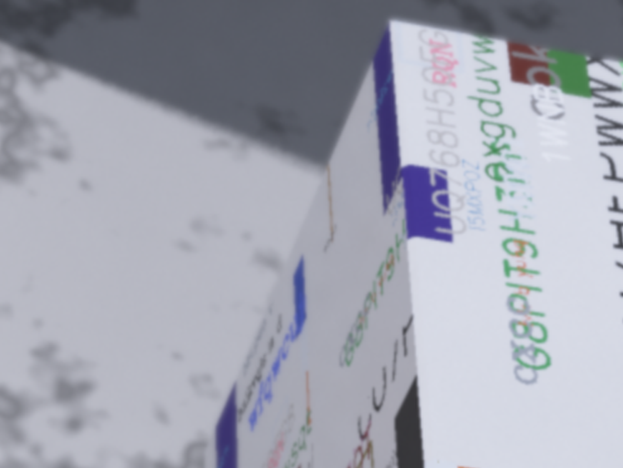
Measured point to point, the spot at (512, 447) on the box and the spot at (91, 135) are 16.8 cm apart.
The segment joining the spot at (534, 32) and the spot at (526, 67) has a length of 15.8 cm.
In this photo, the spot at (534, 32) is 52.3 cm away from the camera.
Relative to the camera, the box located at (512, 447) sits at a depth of 32.2 cm.
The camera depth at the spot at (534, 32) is 52.3 cm.
